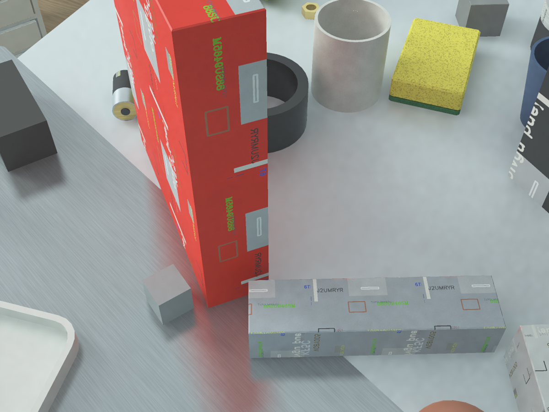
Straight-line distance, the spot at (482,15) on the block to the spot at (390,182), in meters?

Estimated: 0.26 meters.

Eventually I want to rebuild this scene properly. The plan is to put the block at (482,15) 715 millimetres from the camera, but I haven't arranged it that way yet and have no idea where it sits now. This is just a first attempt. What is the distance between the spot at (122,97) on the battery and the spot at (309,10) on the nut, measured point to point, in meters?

My estimate is 0.259 meters.

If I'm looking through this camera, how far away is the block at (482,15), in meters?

The block at (482,15) sits about 0.772 meters away.

